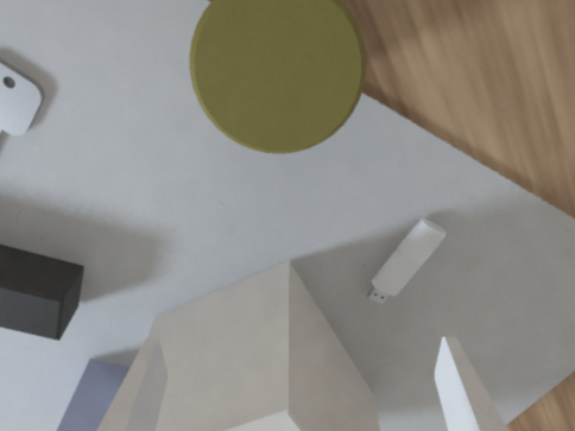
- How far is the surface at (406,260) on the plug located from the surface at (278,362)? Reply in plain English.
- In the real scene, the surface at (406,260) on the plug and the surface at (278,362) are separated by 7.2 cm, point to point.
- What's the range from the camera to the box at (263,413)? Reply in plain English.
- The box at (263,413) is at a depth of 14.4 cm.
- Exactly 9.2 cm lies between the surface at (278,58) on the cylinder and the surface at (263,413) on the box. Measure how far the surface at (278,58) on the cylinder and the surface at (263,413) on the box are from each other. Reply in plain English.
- The Euclidean distance from the surface at (278,58) on the cylinder to the surface at (263,413) on the box measures 9.2 cm.
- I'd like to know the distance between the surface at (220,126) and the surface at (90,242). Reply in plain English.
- The 3D distance between the surface at (220,126) and the surface at (90,242) comes to 10 cm.
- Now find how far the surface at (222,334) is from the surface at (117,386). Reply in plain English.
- Measured point to point, the surface at (117,386) and the surface at (222,334) are 7.2 cm apart.
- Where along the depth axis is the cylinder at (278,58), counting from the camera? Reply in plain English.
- The camera depth at the cylinder at (278,58) is 10.6 cm.
